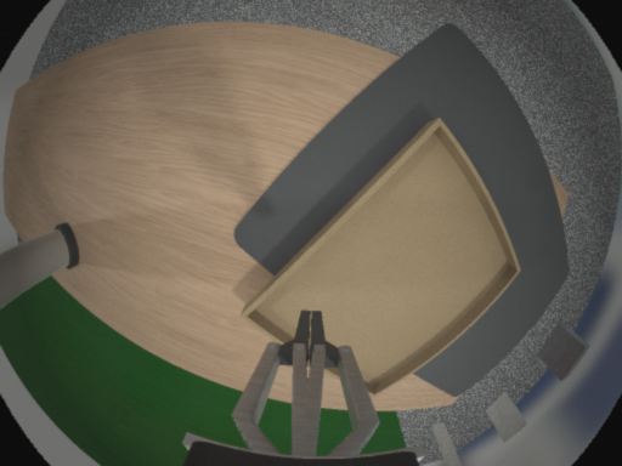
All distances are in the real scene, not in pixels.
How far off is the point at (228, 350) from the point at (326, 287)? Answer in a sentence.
As the crow flies, the point at (326, 287) to the point at (228, 350) is 18 centimetres.
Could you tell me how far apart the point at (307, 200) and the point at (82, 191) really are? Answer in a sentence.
The direct distance between the point at (307, 200) and the point at (82, 191) works out to 37.5 centimetres.
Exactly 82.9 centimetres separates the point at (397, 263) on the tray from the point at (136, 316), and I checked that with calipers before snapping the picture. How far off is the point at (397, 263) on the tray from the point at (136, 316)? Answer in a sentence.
The 3D distance between the point at (397, 263) on the tray and the point at (136, 316) comes to 82.9 centimetres.
